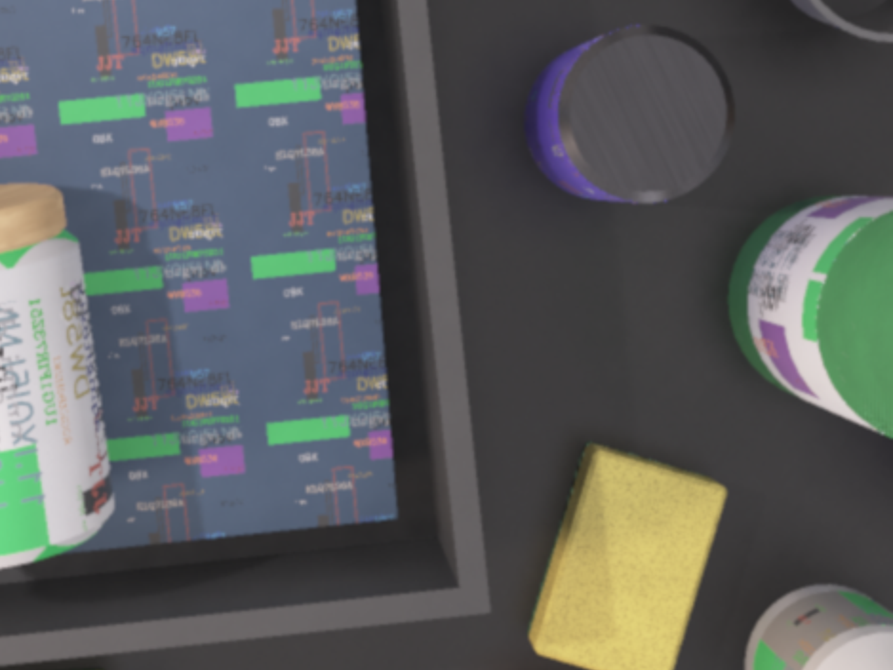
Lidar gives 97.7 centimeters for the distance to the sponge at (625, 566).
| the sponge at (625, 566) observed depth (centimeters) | 97.7 |
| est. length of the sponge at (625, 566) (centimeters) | 9.6 |
